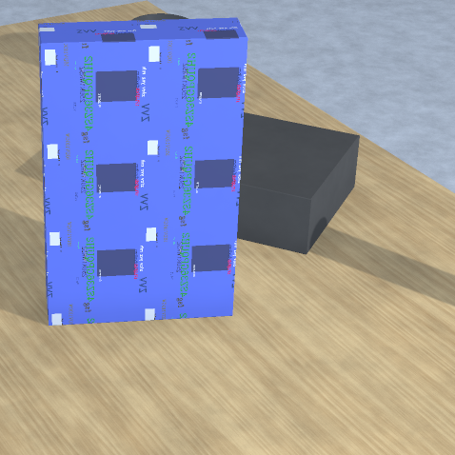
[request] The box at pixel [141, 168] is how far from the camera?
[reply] 1.2 metres
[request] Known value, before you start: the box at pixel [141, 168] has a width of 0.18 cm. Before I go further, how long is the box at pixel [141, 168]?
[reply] 0.3 metres
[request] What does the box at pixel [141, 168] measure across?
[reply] It looks closer to 0.18 metres, so I'd double-check that 0.18 cm.
